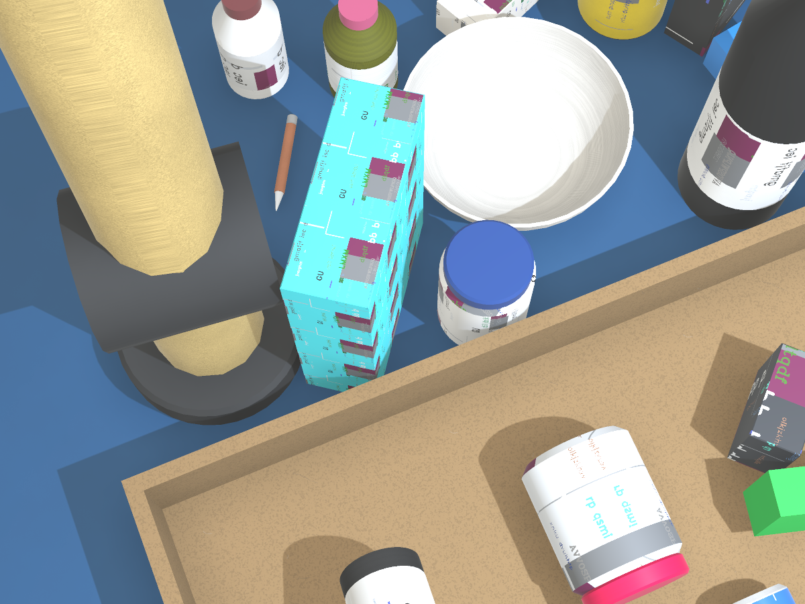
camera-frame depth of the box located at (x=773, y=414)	93.6 cm
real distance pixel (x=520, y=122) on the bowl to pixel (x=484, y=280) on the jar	21.1 cm
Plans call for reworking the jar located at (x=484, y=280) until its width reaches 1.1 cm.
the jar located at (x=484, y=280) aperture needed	6.9 cm
